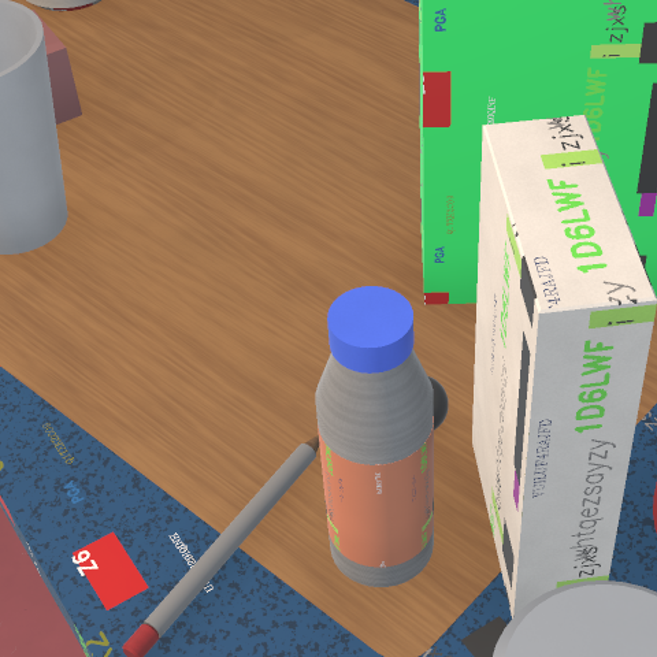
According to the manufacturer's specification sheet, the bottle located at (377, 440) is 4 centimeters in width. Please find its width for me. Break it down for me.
Physical size = 4.0 cm (as stated)
So the width is 4.0 cm.
